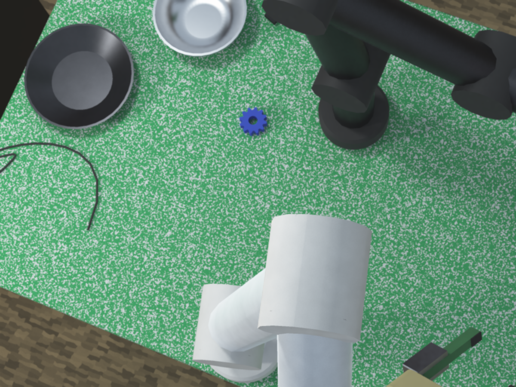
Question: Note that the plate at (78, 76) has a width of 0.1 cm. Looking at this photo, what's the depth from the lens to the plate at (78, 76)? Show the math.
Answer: 0.1 cm can't be right, so I'll go by the picture.
Actual span ≈ 15.0 cm
Opposite edges: (24, 76), (133, 76)
Span in the image = 133 - 24 = 109 px
Focal length ≈ 1120 px
Depth = focal length × actual span / span in the image = 1120 × 15.0 / 109 = 154.1 cm
